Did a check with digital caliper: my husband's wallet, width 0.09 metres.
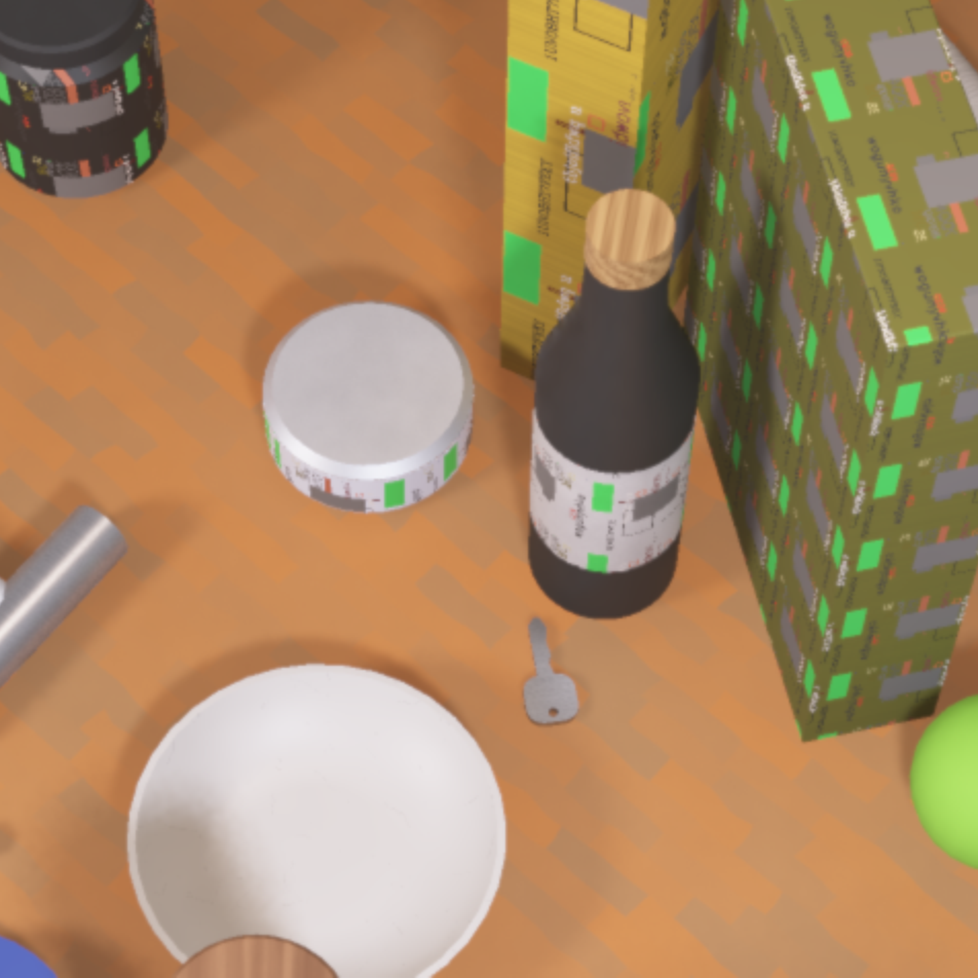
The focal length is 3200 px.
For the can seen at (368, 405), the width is 0.08 metres.
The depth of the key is 1.25 metres.
